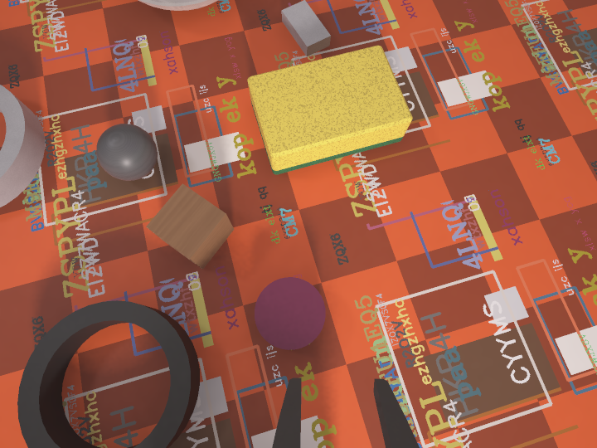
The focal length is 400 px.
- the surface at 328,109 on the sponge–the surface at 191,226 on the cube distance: 0.125 m.
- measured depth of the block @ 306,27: 0.327 m.
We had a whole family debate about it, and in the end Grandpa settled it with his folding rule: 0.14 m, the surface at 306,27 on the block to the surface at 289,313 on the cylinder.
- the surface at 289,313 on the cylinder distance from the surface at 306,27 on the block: 0.14 m.
